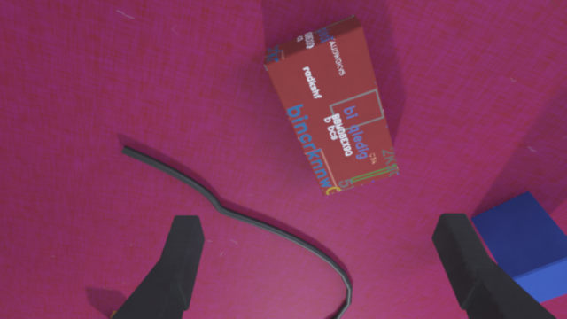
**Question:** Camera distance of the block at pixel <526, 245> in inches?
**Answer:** 9.1

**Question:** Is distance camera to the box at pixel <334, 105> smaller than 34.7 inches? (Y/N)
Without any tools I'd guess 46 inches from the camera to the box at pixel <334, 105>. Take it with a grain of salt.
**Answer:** Y

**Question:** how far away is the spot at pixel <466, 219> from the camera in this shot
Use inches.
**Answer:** 4.5

